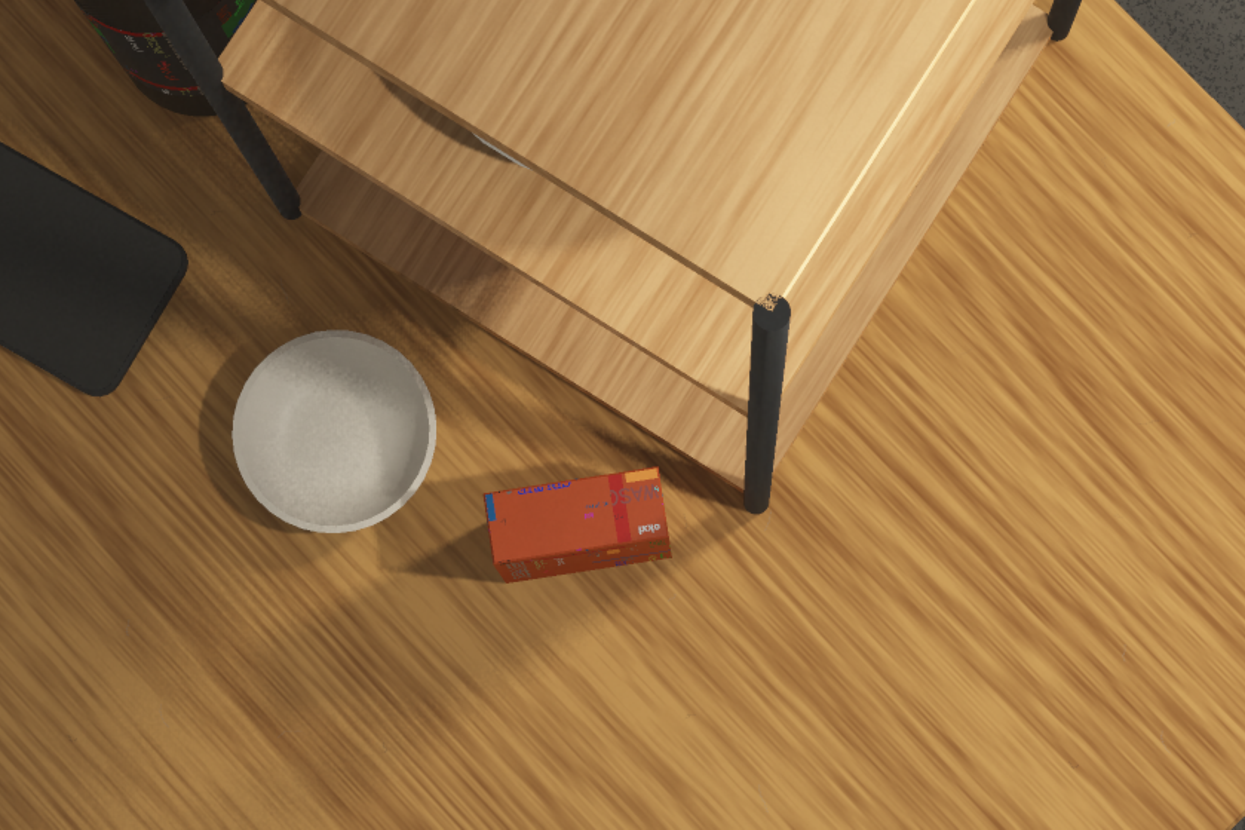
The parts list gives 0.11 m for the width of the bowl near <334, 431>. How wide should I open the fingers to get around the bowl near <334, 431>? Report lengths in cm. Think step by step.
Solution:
Actual span ≈ 11.0 cm (given)
There's nothing to calculate: the width is 11.0 cm.
